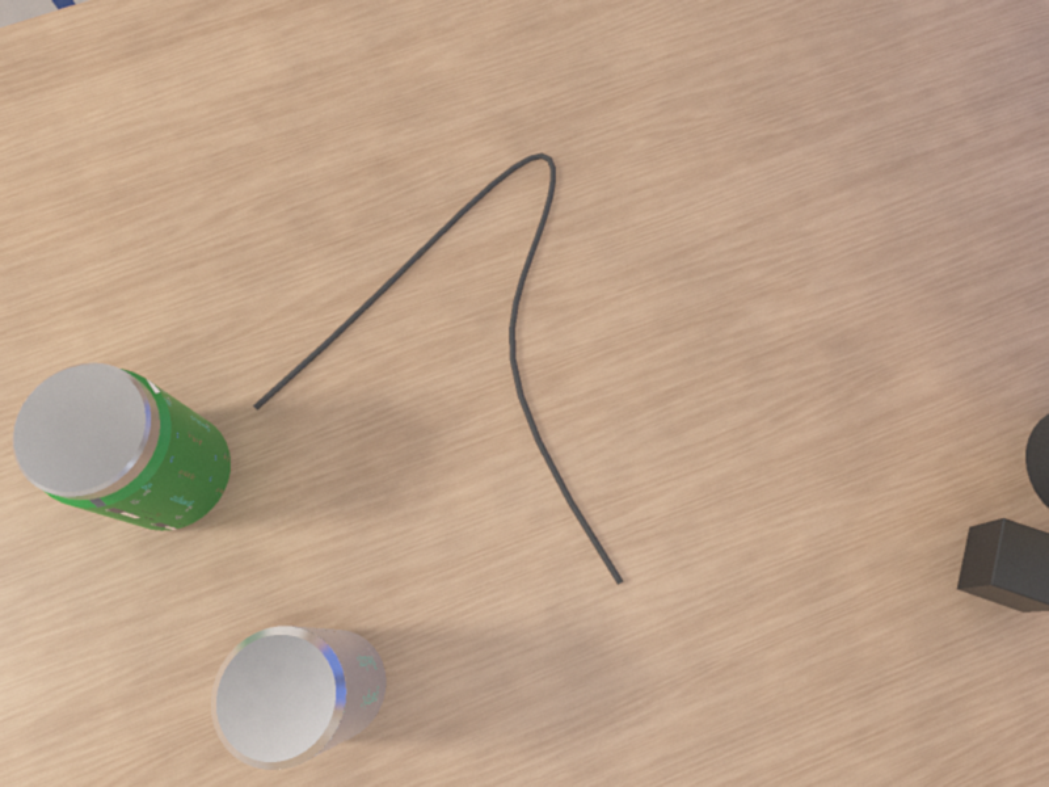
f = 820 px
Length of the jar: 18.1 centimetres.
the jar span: 18.1 centimetres.
